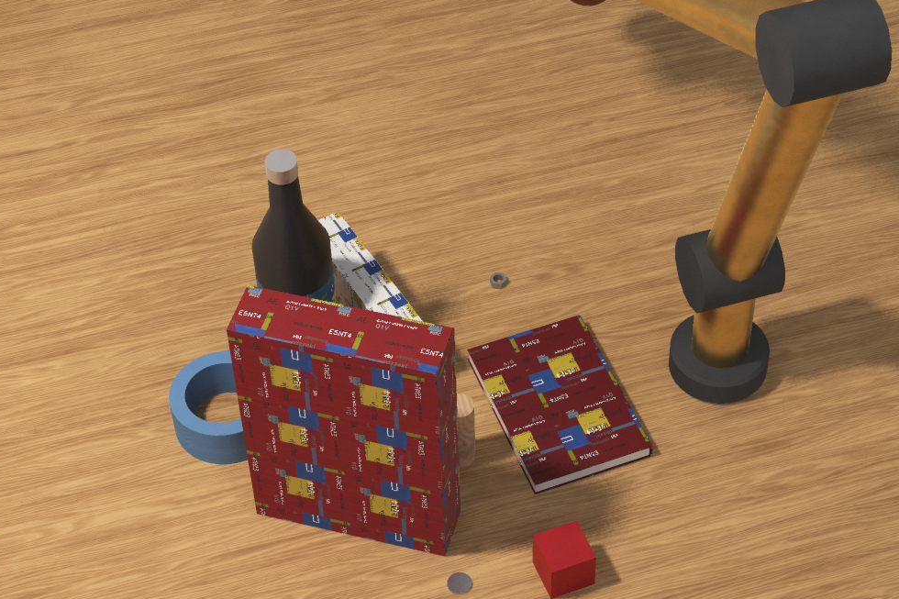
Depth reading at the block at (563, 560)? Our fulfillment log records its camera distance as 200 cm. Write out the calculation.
Distance = 200.0 cm (your figure)
So the depth is 200.0 cm.
